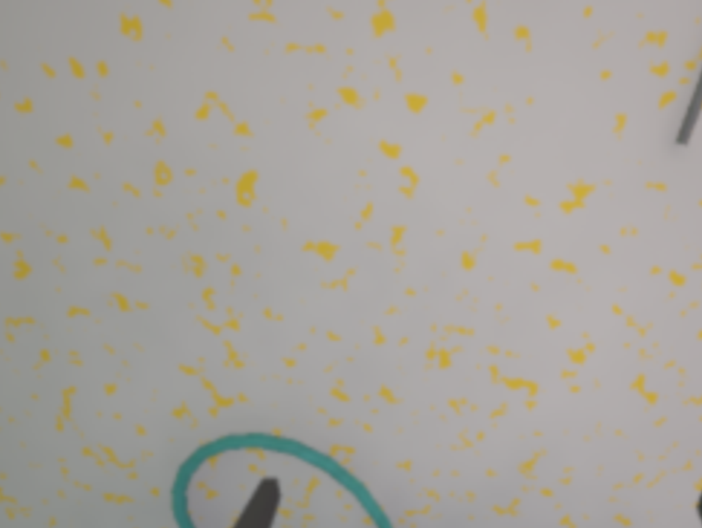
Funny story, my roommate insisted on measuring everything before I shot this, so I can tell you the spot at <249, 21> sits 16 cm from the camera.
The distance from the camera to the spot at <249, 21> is 16 cm.
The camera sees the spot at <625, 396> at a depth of 17.6 cm.
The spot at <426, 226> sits 16.9 cm from the camera.
